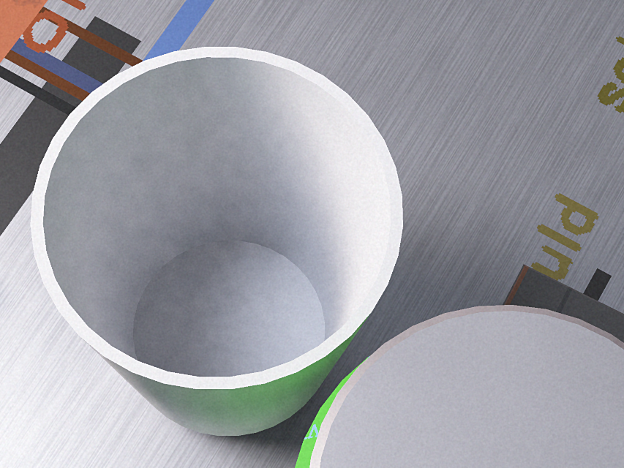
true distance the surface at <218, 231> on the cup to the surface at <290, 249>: 2 centimeters
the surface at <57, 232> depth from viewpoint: 38 centimeters
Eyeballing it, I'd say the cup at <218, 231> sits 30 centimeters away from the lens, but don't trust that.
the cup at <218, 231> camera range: 46 centimeters
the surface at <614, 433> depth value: 30 centimeters
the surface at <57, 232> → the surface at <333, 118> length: 8 centimeters
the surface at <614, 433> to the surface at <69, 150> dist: 16 centimeters
